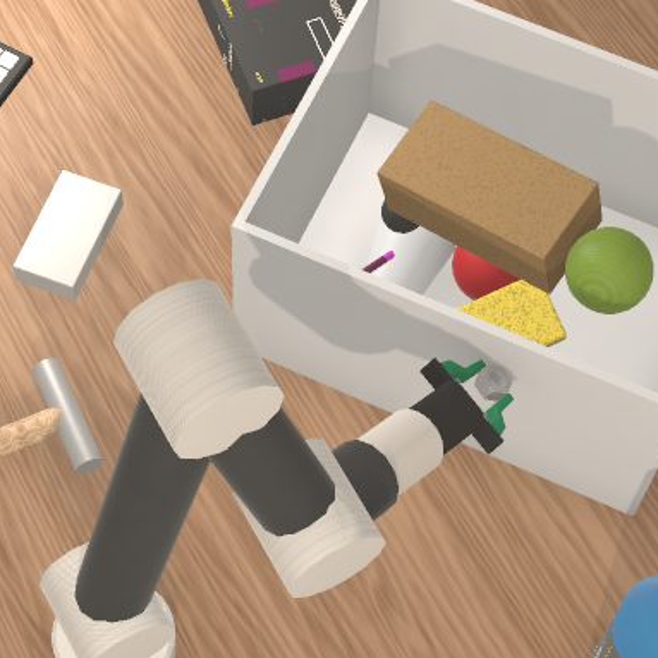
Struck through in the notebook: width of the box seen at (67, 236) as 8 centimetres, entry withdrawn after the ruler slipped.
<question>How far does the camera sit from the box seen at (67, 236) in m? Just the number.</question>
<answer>1.71</answer>
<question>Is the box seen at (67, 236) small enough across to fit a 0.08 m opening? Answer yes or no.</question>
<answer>Yes.</answer>
